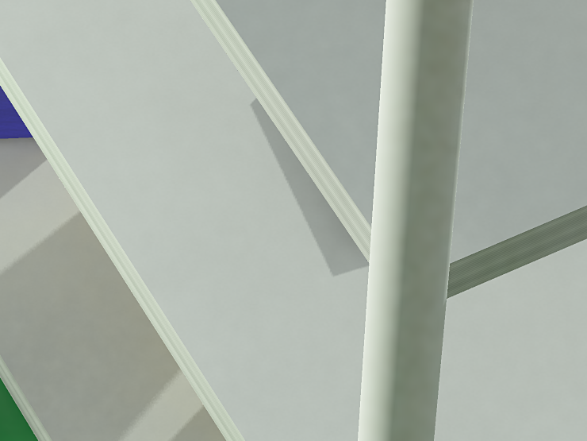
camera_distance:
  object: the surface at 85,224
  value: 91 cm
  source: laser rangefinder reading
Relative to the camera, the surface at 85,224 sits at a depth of 91 cm.
